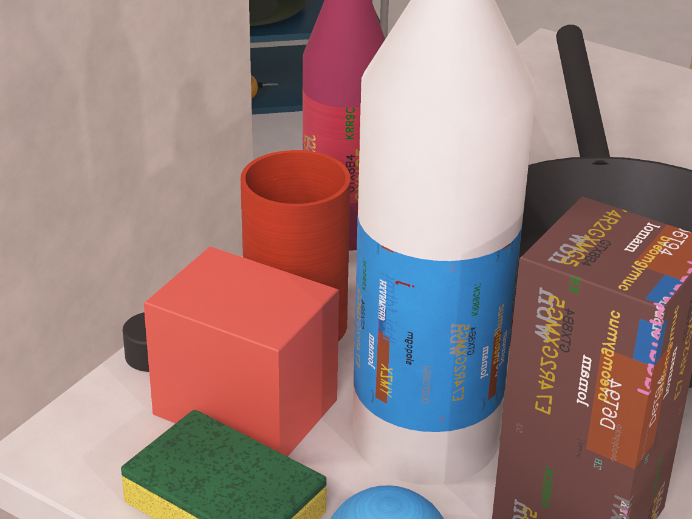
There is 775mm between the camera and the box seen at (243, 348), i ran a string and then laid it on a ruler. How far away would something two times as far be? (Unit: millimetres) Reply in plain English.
That comes to 1550mm.

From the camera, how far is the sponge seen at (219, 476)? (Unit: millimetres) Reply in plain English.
763mm from the camera.

